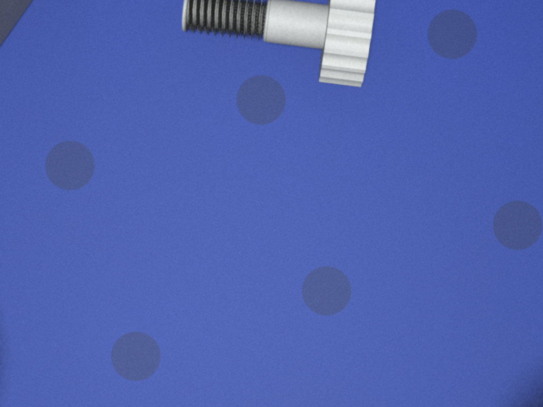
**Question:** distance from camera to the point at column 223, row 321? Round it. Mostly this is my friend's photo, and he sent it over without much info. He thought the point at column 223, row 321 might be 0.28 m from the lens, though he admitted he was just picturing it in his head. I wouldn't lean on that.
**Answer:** Around 0.3 m.

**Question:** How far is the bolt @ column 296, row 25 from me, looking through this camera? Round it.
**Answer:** That's 0.28 m.

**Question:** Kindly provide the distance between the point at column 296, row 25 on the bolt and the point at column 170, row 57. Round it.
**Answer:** I'd say 0.04 m.

